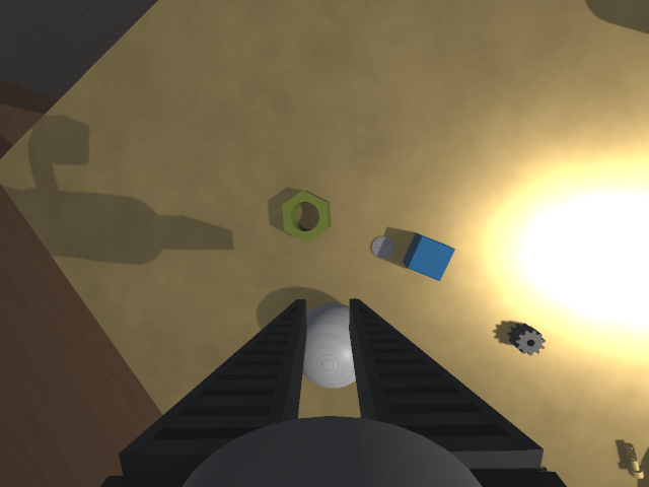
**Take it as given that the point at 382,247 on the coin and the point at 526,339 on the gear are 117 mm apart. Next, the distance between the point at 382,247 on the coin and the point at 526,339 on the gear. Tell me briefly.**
It's 117 mm.

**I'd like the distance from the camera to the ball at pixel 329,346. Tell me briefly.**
The camera is 174 mm from the ball at pixel 329,346.

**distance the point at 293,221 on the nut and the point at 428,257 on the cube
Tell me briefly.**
I get 98 mm.

